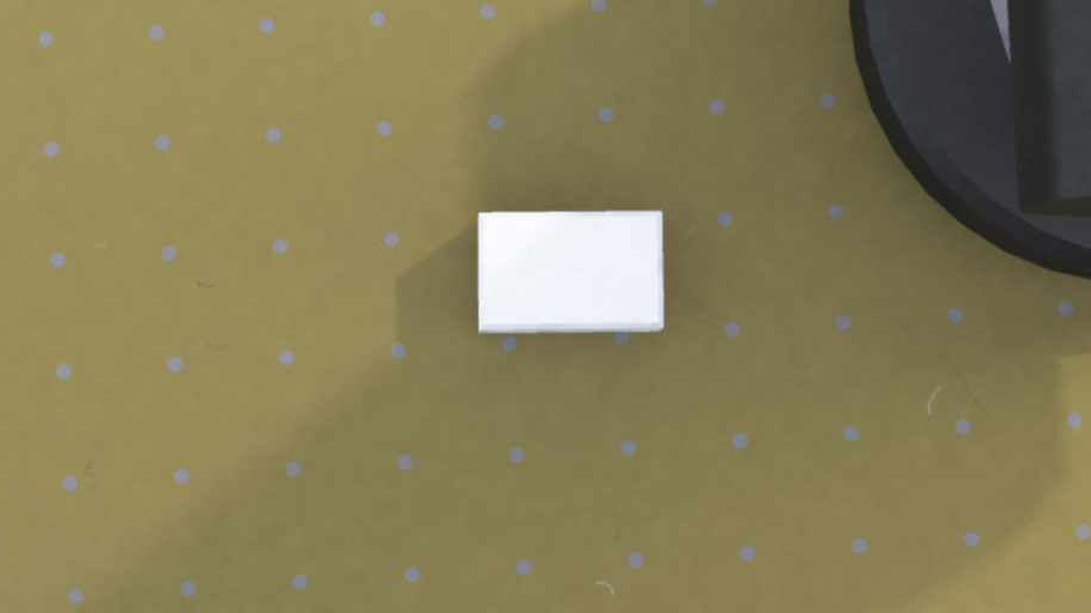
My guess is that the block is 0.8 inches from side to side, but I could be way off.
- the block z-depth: 28.6 inches.
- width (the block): 1 inch.
